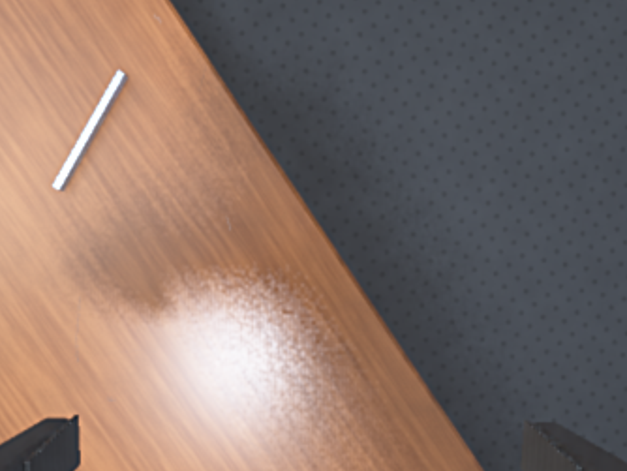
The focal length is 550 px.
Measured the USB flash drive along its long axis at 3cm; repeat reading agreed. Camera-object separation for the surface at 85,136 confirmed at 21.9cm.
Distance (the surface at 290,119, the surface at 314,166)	8.2cm.
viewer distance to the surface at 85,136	21.9cm.
